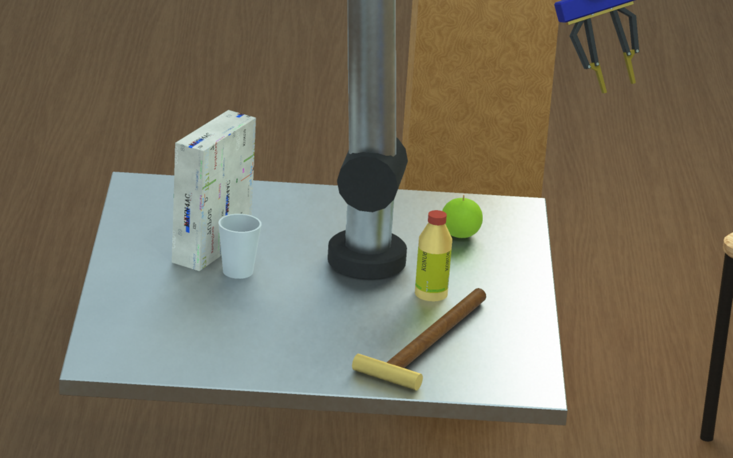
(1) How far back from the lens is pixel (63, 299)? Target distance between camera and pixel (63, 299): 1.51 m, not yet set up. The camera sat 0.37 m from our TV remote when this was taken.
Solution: 5.72 m
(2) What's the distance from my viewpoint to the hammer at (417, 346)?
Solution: 4 m
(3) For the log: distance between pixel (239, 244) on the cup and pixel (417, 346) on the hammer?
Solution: 0.38 m
